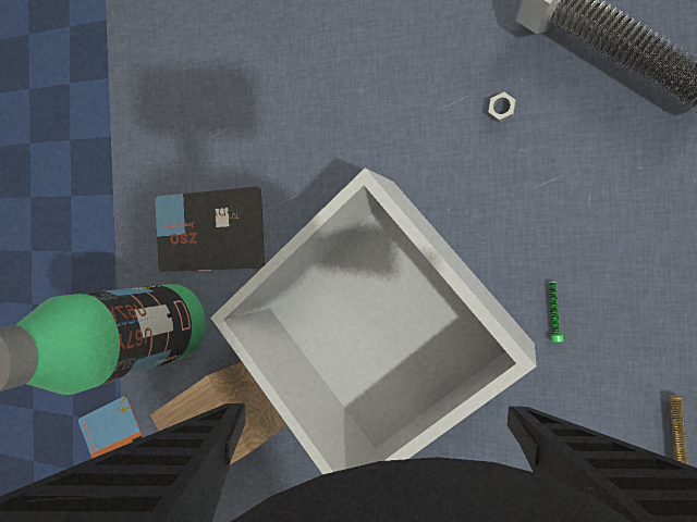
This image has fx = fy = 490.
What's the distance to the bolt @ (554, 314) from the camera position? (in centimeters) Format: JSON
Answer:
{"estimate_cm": 26}
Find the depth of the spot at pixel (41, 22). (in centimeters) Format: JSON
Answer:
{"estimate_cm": 38.7}
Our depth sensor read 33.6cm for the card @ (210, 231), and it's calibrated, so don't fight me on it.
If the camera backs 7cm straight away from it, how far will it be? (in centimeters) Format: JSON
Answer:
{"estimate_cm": 40.6}
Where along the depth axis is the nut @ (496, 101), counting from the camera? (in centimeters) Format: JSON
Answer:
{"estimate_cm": 26.7}
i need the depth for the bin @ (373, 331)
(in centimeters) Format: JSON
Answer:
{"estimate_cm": 29.6}
